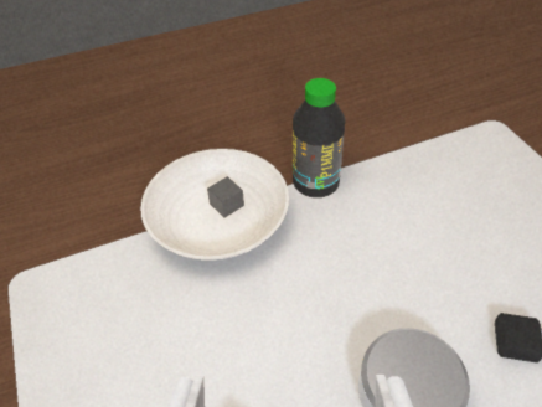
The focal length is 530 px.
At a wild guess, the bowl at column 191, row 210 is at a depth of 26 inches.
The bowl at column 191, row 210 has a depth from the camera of 23 inches.
